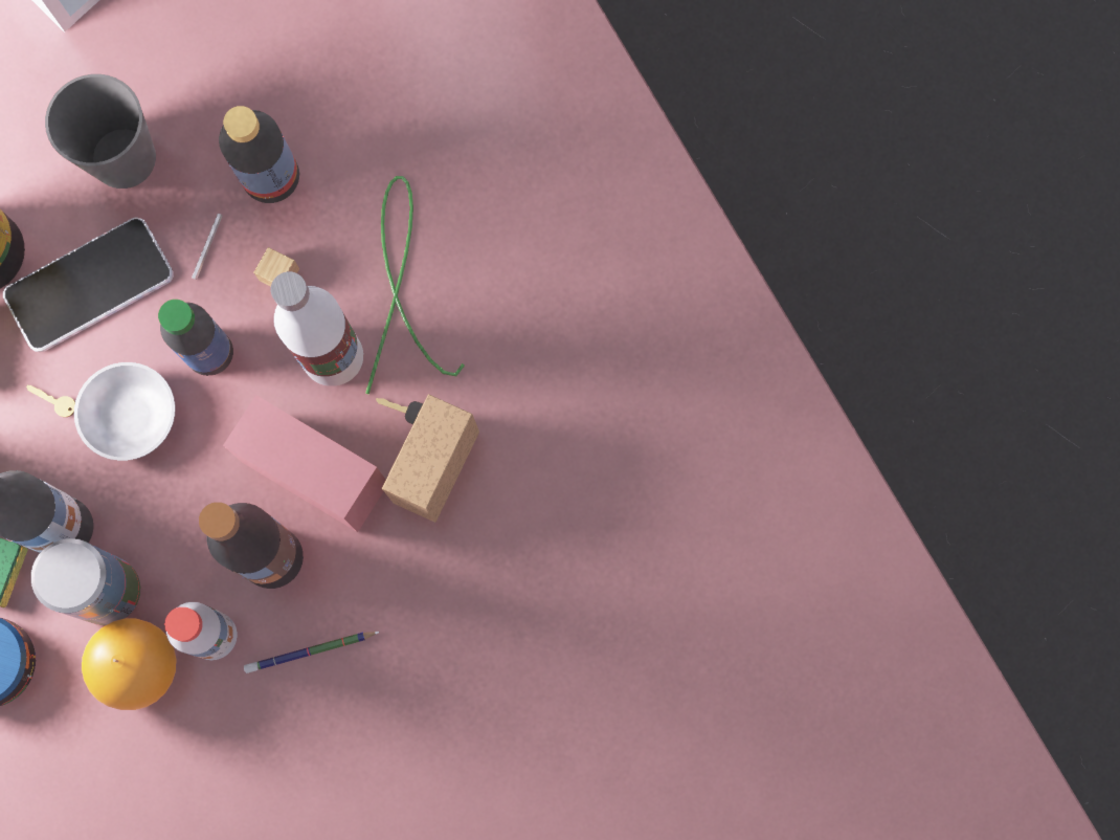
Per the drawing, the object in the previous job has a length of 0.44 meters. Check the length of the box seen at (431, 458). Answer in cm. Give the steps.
Distance ≈ 160.6 cm
Edges: (407, 508), (456, 406)
Size in pixels = √((456 - 407)² + (508 - 406)²) = 113 px
Focal length ≈ 1750 px
True size = distance · size in pixels / focal length = 160.6 · 113 / 1750 = 10.4 cm
